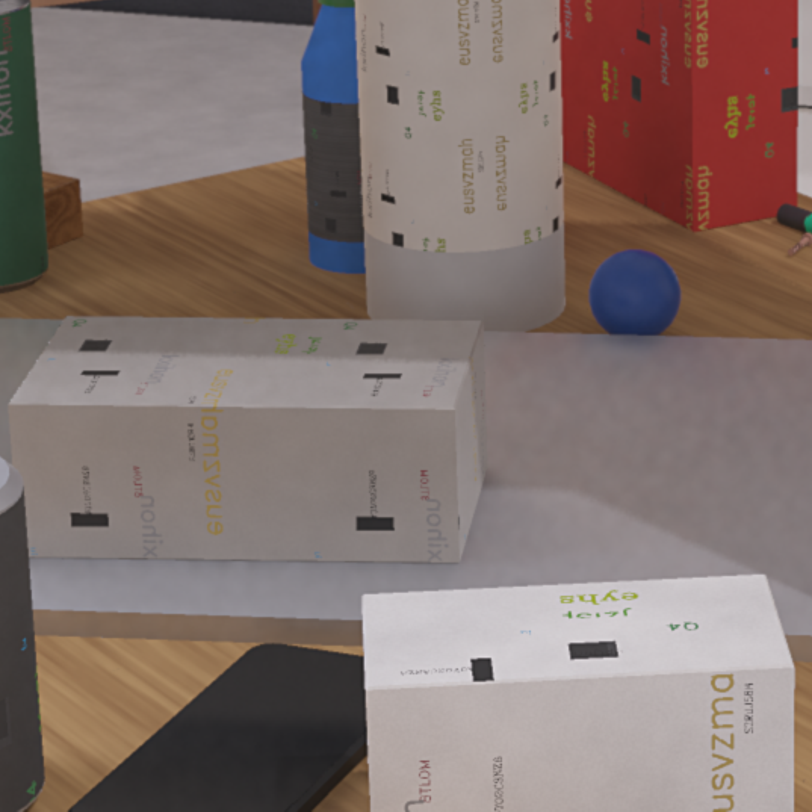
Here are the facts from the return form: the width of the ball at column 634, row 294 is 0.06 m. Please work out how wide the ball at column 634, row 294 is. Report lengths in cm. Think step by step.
Physical span = 6.0 cm (from the question)
So the width is 6.0 cm.
